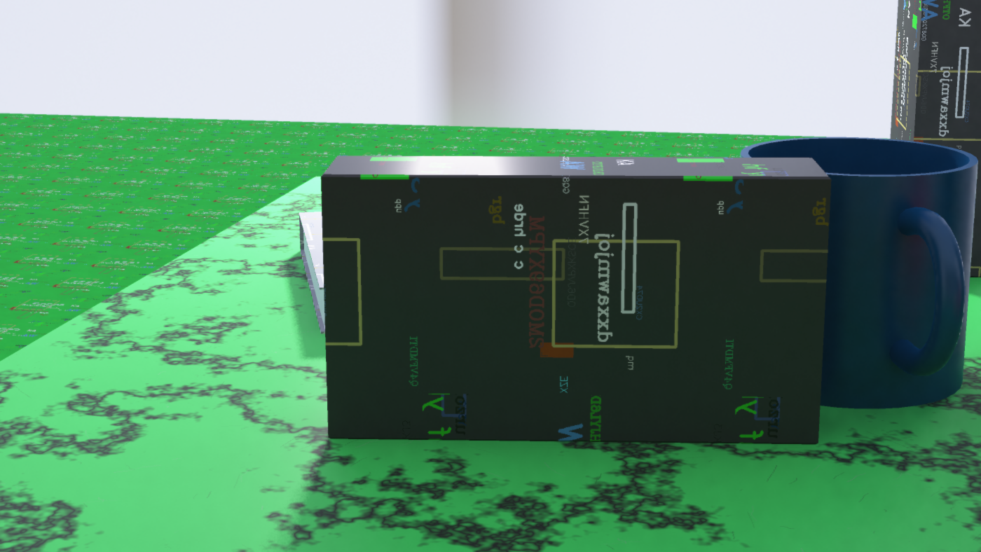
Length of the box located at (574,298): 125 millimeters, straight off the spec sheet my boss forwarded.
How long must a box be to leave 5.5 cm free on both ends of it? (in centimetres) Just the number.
23.5
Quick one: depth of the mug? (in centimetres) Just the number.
42.8
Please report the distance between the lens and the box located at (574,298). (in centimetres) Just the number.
40.3
